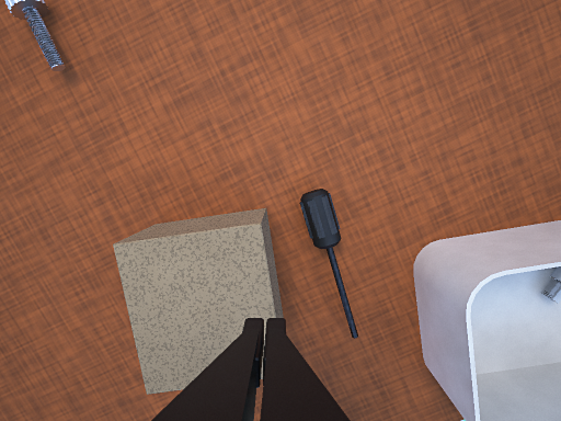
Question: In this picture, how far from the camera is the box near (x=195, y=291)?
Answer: about 201 millimeters

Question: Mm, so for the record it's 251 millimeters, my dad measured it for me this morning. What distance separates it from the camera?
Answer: 251 millimeters

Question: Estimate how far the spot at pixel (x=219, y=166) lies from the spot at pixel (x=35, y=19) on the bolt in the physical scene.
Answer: about 202 millimeters

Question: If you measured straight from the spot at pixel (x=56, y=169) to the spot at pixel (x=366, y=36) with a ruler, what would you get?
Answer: about 328 millimeters

